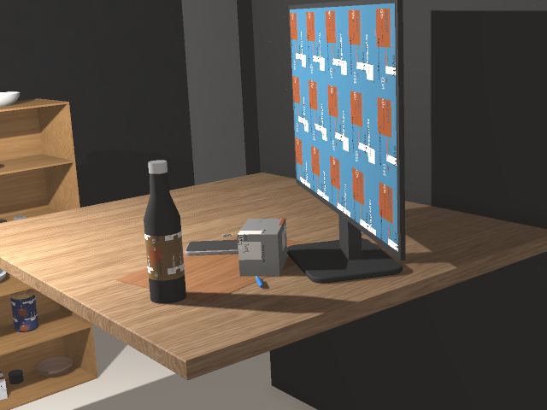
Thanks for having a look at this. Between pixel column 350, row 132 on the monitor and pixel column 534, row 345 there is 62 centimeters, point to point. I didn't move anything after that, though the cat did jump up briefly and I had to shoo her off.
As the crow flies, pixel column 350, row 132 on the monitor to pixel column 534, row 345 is 62 centimeters.
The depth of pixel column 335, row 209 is 132 centimeters.
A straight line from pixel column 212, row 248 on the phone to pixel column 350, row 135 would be 35 centimeters long.
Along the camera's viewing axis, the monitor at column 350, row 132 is 120 centimeters out.
